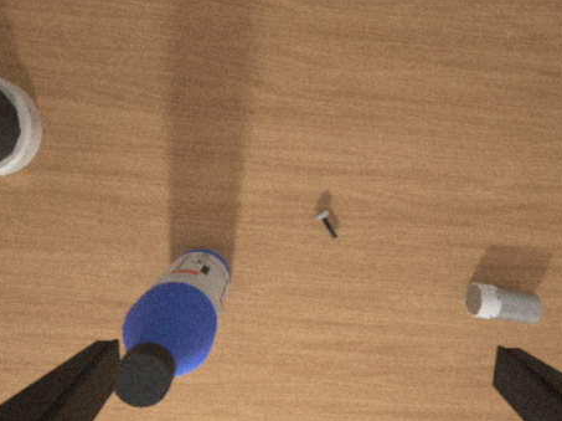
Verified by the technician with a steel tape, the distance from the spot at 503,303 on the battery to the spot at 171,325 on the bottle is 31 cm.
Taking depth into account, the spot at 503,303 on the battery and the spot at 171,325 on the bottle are 31 cm apart.
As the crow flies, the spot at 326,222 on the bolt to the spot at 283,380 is 17.1 cm.
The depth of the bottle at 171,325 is 23.3 cm.
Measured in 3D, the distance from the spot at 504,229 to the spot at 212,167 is 29.9 cm.
